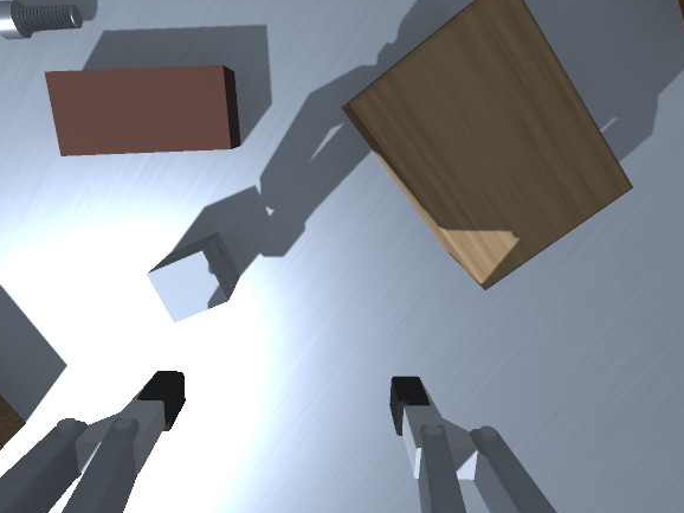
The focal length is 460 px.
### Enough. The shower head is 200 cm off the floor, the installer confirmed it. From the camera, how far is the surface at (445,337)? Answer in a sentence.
The camera is separated from the surface at (445,337) by 21.4 cm.

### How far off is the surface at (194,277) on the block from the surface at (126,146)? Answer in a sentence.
The vector from the surface at (194,277) on the block to the surface at (126,146) has a length of 5.3 cm.

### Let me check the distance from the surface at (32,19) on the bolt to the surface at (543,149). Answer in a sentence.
The straight-line distance between the surface at (32,19) on the bolt and the surface at (543,149) is 18 cm.

